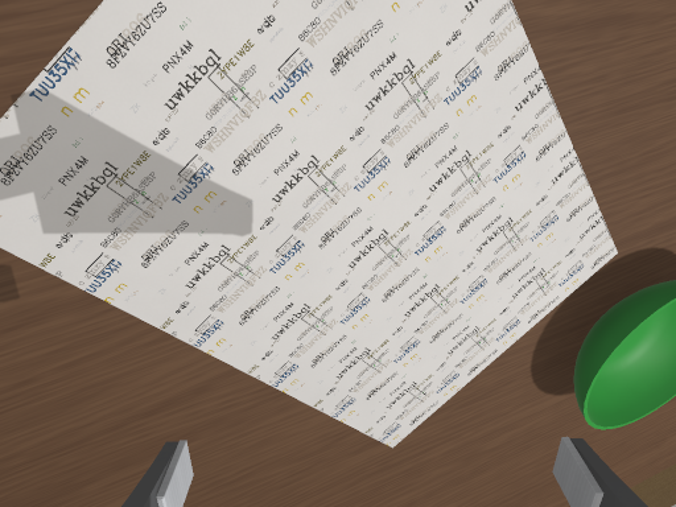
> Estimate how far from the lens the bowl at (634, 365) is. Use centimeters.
37 cm.
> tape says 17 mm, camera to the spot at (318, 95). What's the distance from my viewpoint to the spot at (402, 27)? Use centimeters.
17 cm.
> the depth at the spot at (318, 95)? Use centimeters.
I think there's been a mix-up: it looks like 17 cm, not 17 mm.
